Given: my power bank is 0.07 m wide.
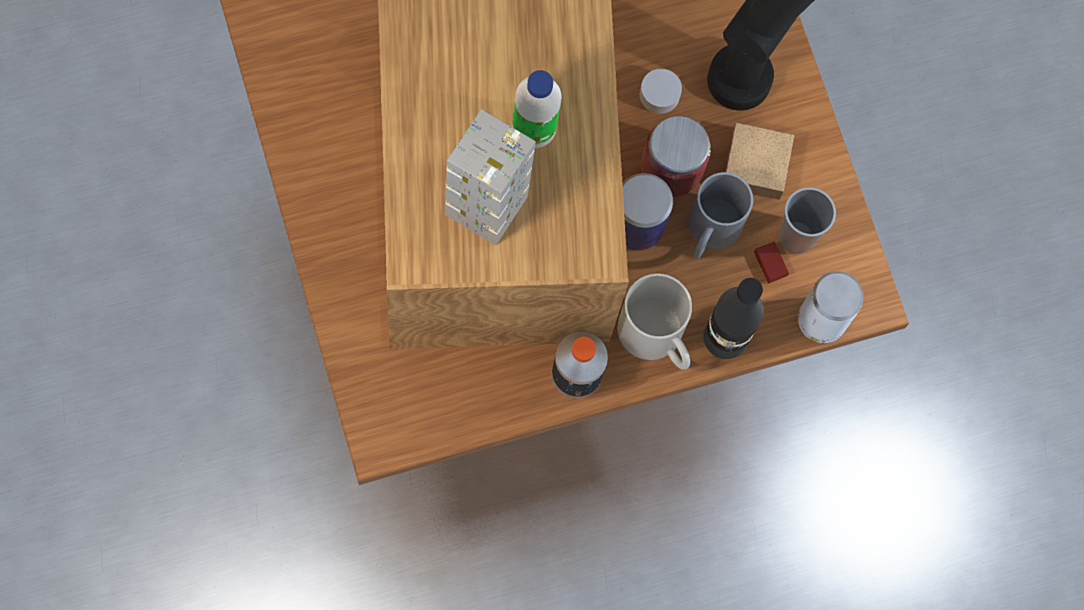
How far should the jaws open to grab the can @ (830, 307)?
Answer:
about 0.06 m
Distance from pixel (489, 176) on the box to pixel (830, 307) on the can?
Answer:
about 0.58 m
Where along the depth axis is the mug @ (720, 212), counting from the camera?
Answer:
about 3.01 m
